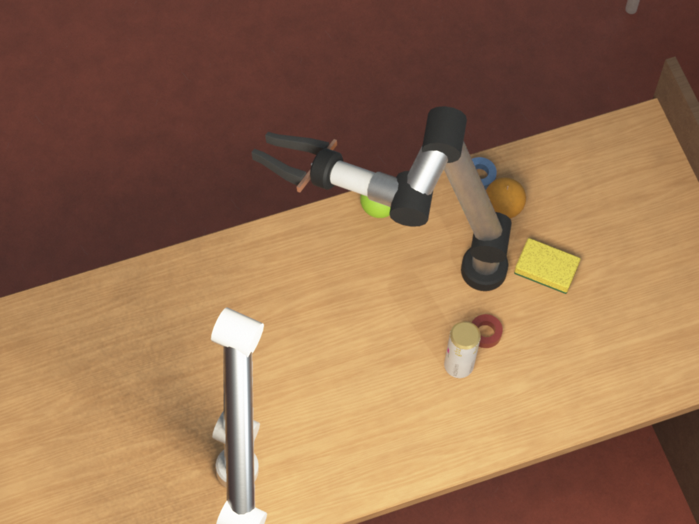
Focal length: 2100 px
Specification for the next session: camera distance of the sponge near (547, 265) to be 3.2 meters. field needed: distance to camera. 3.79 meters.
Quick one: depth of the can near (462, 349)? 3.6 meters.
